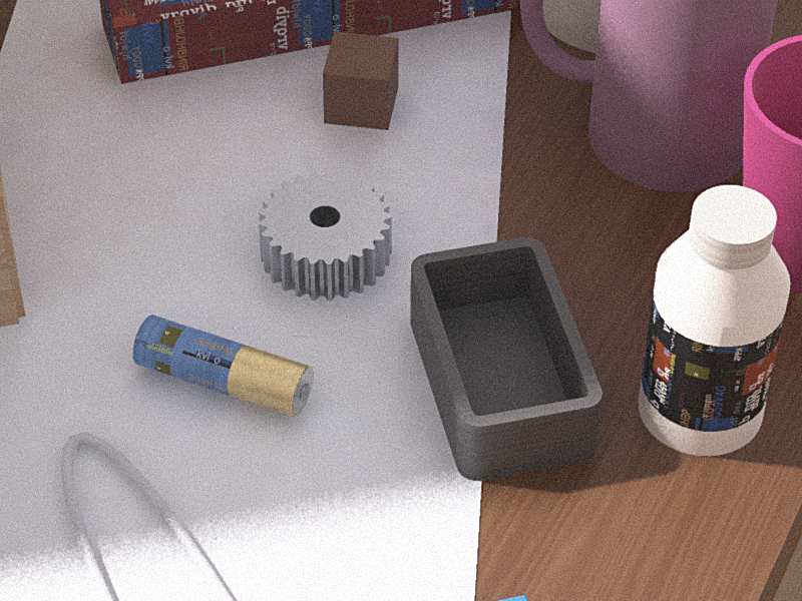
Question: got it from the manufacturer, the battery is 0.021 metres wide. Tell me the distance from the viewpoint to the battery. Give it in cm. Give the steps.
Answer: True span ≈ 2.1 cm (your figure)
Edge pixels: (214, 390), (231, 339)
Apparent span = √((231 - 214)² + (390 - 339)²) = 54 px
Focal length ≈ 2040 px
Distance = focal length · true span / apparent span = 2040 · 2.1 / 54 = 79.3 cm
